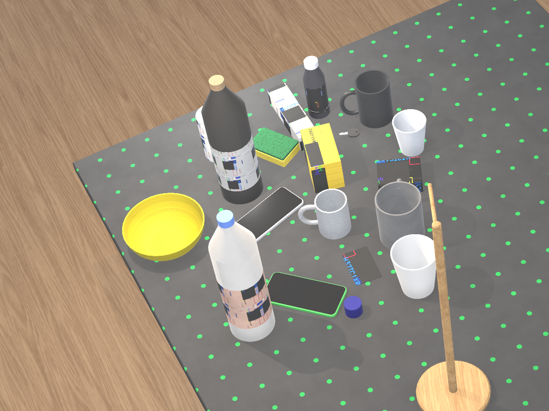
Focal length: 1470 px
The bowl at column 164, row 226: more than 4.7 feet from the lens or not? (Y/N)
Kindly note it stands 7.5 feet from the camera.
Y
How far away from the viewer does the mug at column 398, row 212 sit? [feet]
7.3
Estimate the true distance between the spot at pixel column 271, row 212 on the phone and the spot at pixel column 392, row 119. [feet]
0.9
